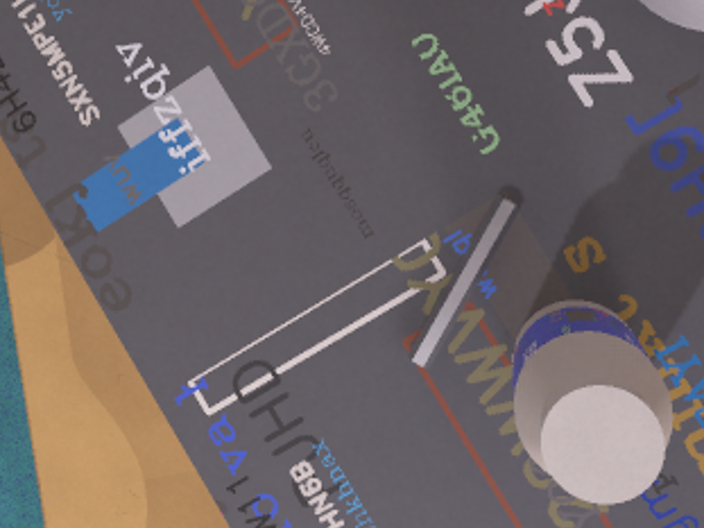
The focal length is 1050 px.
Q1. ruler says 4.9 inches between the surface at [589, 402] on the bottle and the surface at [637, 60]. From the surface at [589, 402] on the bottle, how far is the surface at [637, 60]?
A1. 4.9 inches

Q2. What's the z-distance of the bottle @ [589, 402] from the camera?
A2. ~9.8 inches

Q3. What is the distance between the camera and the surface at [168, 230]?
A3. ~13.8 inches

